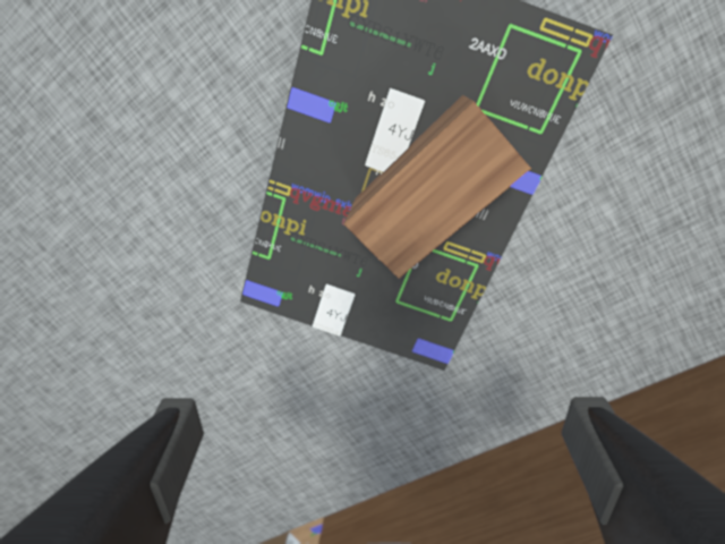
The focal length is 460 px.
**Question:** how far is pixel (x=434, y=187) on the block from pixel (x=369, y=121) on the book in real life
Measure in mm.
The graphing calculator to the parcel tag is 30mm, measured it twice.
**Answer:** 58mm

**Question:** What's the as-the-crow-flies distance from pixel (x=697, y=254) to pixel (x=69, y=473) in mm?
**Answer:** 482mm

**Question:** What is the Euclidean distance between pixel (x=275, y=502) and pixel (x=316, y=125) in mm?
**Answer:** 300mm

